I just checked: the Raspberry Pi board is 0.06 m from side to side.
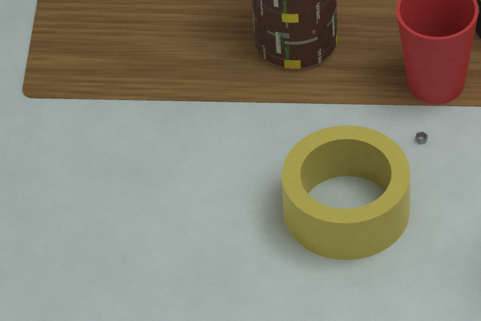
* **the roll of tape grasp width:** 0.11 m.
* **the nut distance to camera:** 2.22 m.
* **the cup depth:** 2.16 m.
